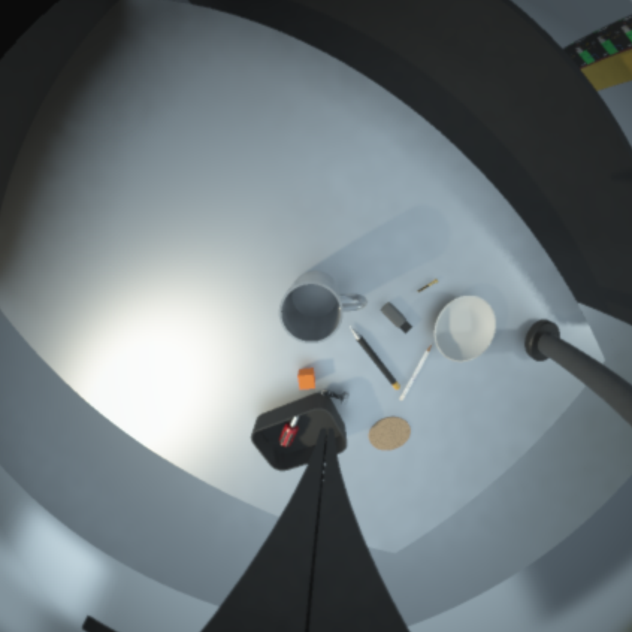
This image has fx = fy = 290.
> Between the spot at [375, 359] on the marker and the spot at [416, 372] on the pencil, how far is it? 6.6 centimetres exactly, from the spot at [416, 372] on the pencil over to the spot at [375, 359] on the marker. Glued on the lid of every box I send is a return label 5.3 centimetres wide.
6.6 centimetres
